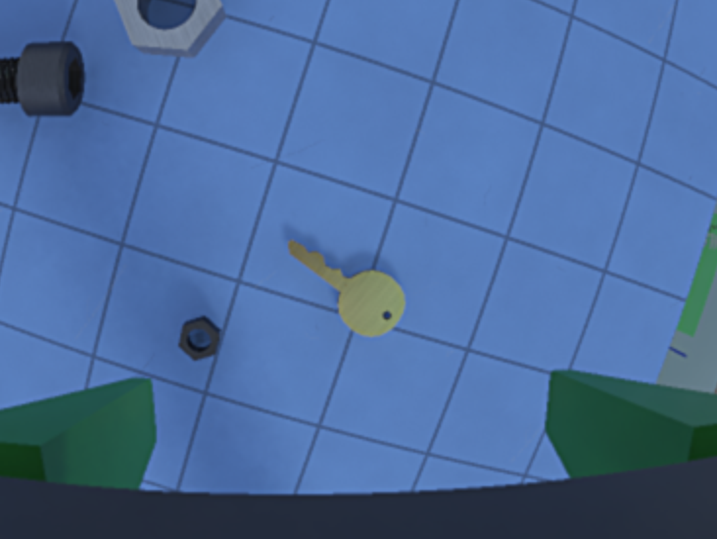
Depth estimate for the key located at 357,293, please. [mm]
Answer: 270 millimetres
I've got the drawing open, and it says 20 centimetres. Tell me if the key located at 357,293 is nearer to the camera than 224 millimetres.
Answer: yes
